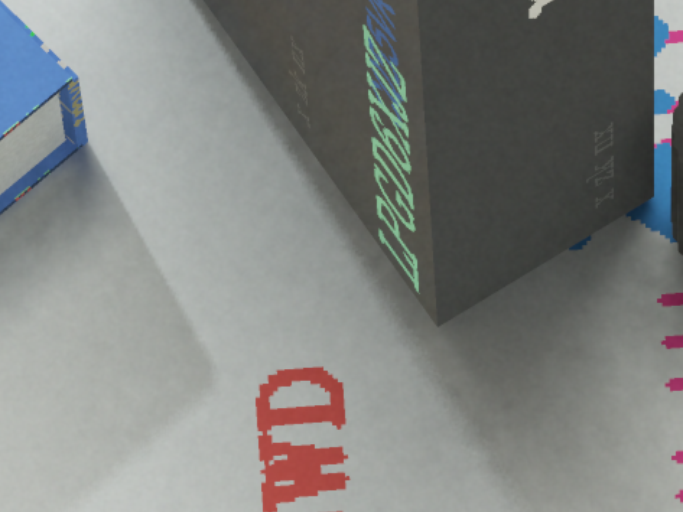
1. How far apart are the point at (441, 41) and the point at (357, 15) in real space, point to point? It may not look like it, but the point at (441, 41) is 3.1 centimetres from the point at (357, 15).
3.1 centimetres
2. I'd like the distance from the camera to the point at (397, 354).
roughly 143.7 centimetres
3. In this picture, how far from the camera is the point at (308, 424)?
roughly 143.2 centimetres
